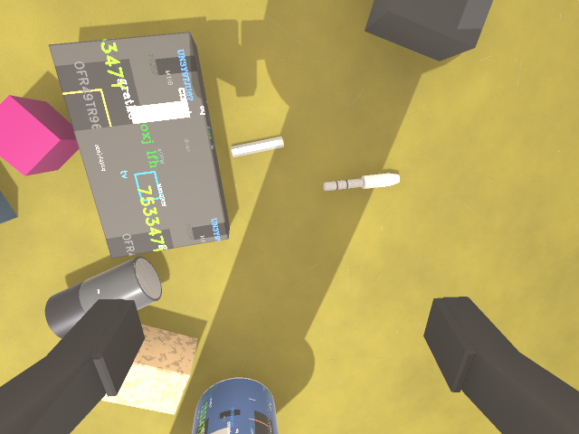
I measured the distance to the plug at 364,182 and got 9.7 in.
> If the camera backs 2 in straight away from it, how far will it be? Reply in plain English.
Going by the figure you gave, it's 11.7 in.
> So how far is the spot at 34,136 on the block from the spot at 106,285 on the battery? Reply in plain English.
I get 3.9 in.
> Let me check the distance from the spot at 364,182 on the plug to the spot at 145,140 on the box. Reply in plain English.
Straight line: 6.2 in.
